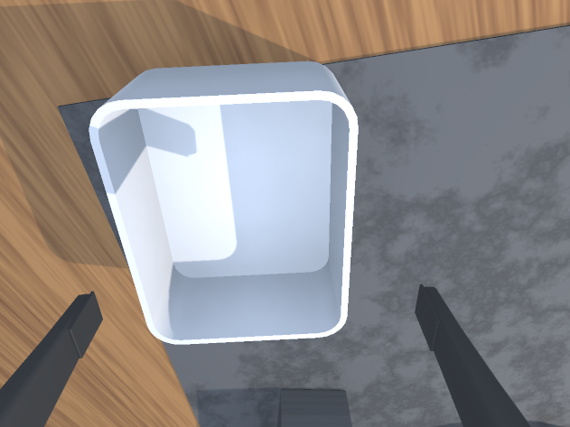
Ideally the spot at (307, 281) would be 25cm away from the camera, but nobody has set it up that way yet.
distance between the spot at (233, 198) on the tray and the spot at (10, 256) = 12.1cm
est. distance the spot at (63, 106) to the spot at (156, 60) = 4.4cm
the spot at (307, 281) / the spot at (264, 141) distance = 7.5cm
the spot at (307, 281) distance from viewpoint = 20.5cm
